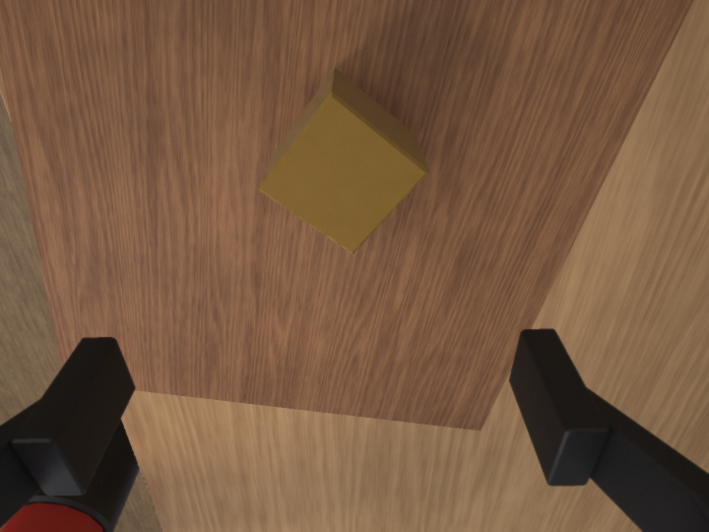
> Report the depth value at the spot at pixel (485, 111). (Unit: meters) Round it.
0.24
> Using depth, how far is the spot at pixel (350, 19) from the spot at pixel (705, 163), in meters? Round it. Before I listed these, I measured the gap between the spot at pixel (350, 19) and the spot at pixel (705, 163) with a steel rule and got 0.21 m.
0.21
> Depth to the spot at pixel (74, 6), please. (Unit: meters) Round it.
0.22
